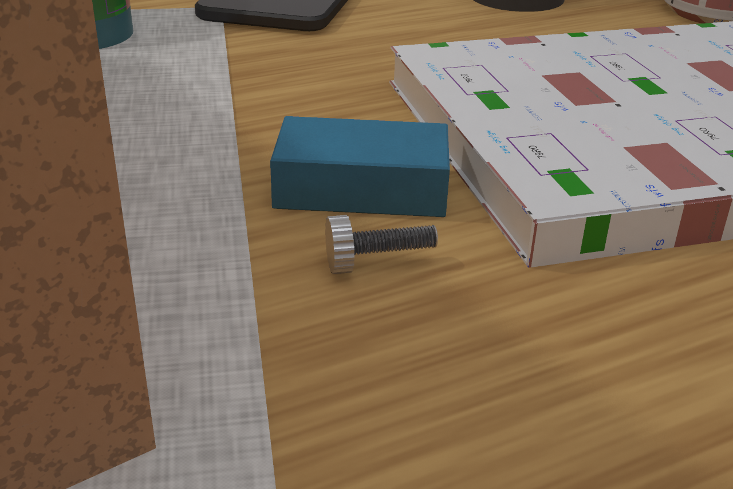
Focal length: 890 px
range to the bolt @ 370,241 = 0.293 m
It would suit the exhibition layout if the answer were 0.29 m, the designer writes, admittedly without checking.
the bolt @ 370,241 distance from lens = 0.293 m
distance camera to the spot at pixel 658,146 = 0.342 m
